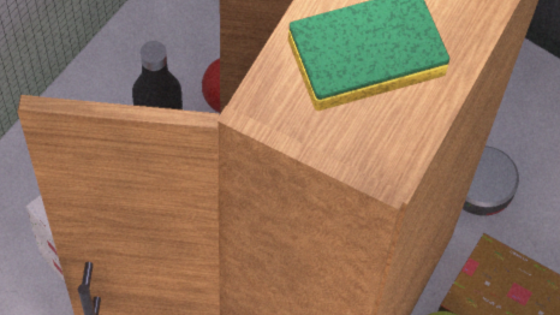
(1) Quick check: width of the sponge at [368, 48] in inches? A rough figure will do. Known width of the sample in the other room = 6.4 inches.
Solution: approx. 3 inches
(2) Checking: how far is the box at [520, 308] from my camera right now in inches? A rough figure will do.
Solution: approx. 66 inches
